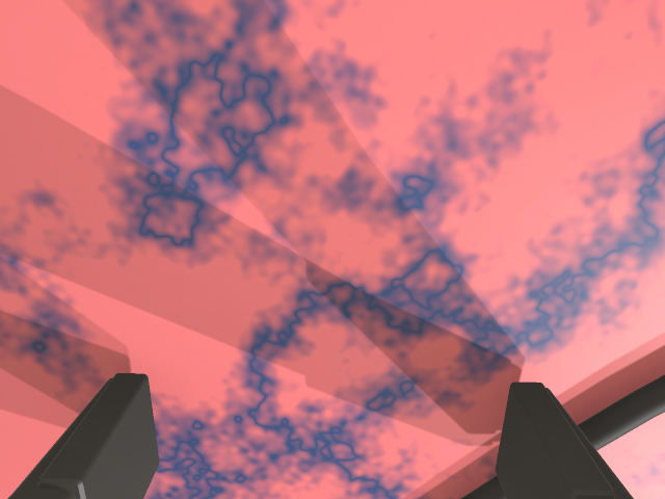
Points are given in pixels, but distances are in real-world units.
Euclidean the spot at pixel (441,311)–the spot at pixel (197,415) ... 58 mm
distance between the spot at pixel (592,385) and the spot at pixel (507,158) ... 55 mm
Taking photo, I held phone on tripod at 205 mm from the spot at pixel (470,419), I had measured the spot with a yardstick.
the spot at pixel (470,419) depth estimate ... 205 mm
